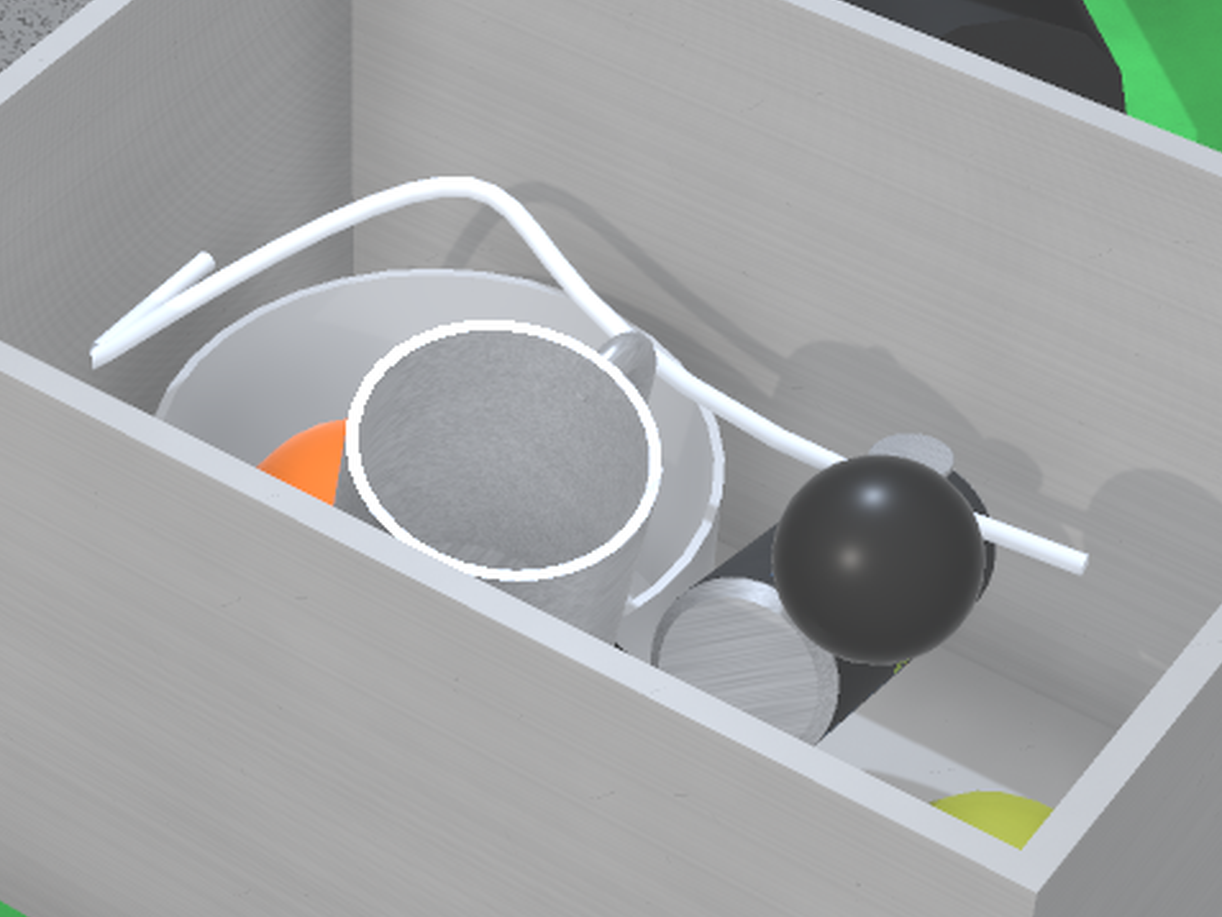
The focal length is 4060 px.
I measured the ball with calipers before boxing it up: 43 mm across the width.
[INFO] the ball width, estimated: 43 mm
